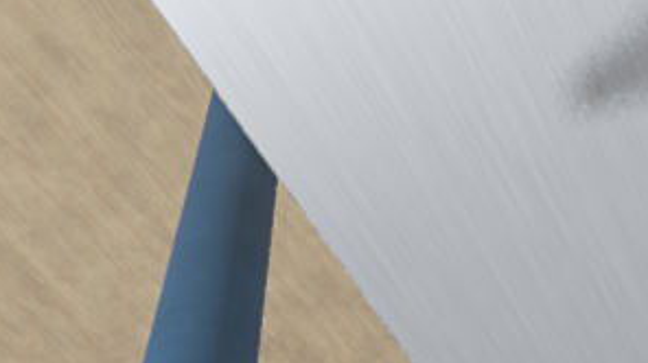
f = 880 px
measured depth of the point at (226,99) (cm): 38
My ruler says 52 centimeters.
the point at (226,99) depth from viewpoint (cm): 52
